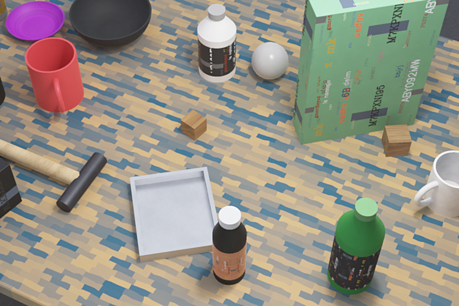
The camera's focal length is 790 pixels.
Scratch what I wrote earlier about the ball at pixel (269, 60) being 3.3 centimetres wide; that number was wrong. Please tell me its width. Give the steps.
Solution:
Depth ≈ 140.0 cm
Edges: (251, 60), (288, 60)
Size in the image = 288 - 251 = 37 px
Physical size = depth * size in the image / focal length = 140.0 * 37 / 790 = 6.6 cm
